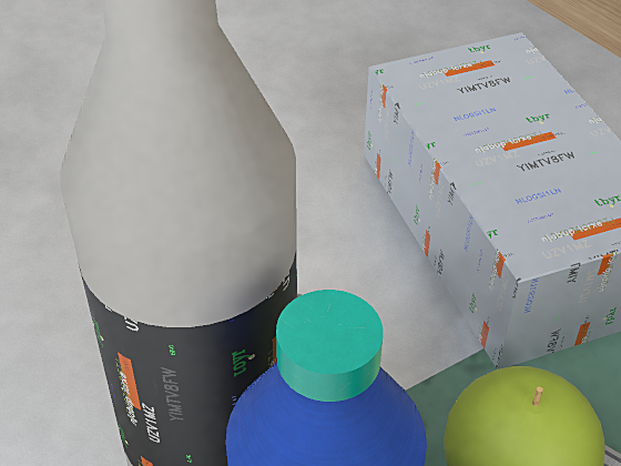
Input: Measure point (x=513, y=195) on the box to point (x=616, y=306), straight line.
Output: About 7.6 centimetres apart.
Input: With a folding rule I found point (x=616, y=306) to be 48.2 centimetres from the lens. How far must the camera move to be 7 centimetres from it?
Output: It works out to 41.2 centimetres.
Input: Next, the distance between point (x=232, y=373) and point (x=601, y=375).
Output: Straight line: 22.7 centimetres.
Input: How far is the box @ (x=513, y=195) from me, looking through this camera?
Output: The depth is 47.4 centimetres.
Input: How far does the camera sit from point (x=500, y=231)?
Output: It's 45.7 centimetres away.
